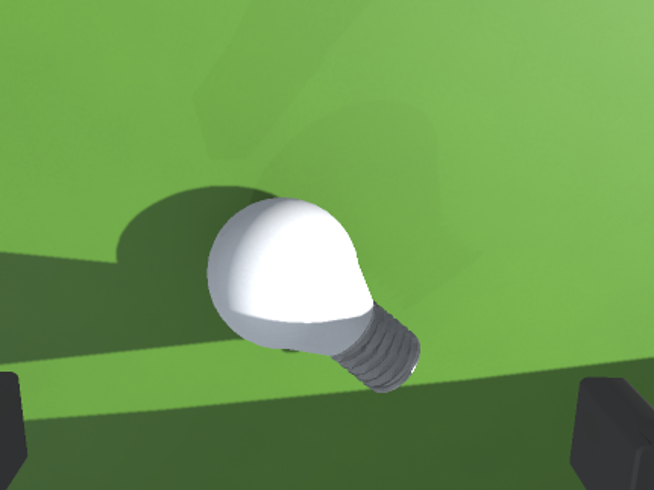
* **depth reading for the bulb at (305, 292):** 13 centimetres
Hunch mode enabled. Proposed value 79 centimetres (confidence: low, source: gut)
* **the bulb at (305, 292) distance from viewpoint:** 13 centimetres
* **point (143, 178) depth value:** 15 centimetres
